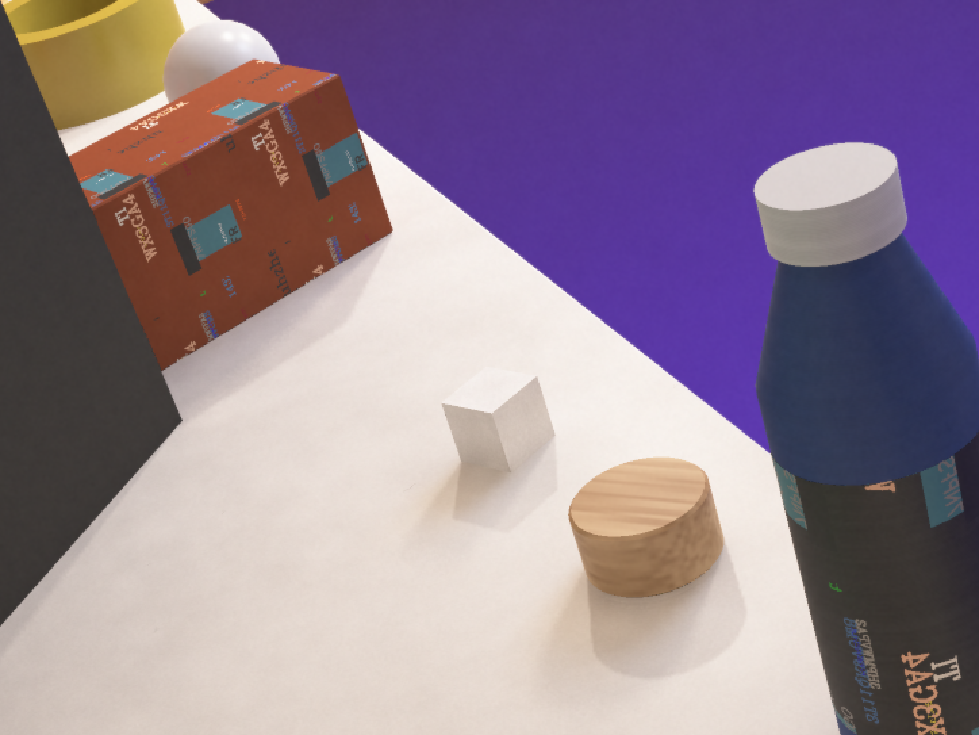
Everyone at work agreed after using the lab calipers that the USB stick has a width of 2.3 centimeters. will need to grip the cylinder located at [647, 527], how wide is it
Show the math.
Distance from the camera ≈ 57.2 cm
Opposite edges: (577, 548), (714, 506)
Size in the image = √((714 - 577)² + (548 - 506)²) = 143 px
Focal length ≈ 2010 px
Real size = distance from the camera · size in the image / focal length = 57.2 · 143 / 2010 = 4.1 cm
